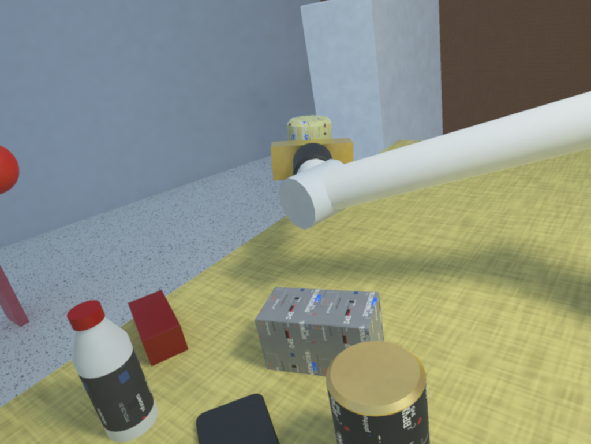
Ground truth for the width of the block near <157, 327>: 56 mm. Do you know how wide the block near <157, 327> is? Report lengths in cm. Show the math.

Physical size ≈ 5.6 cm (from the question)
Answer: 5.6 cm
